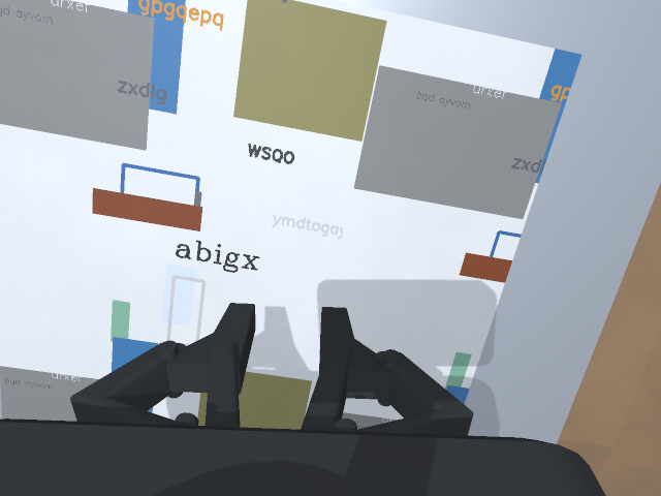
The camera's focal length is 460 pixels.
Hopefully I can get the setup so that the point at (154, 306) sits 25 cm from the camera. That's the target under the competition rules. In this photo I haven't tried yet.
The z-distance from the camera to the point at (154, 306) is 20 cm.
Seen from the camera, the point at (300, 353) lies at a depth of 21 cm.
